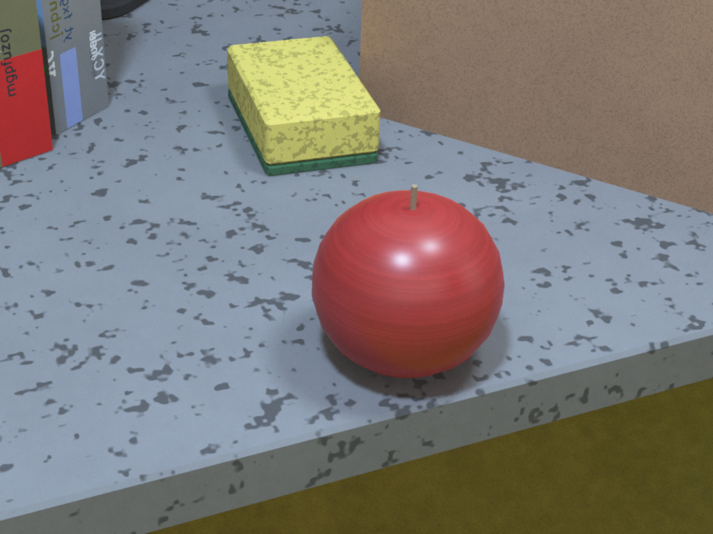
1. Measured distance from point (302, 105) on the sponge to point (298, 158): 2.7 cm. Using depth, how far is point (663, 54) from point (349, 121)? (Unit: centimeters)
16 cm
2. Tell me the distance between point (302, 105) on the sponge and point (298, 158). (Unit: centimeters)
2.7 cm
